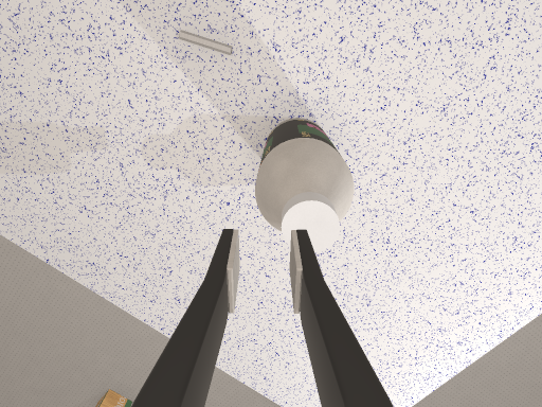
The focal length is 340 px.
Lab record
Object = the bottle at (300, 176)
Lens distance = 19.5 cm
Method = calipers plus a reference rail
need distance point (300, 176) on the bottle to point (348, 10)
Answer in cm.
19.3
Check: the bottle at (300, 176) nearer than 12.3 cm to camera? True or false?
False
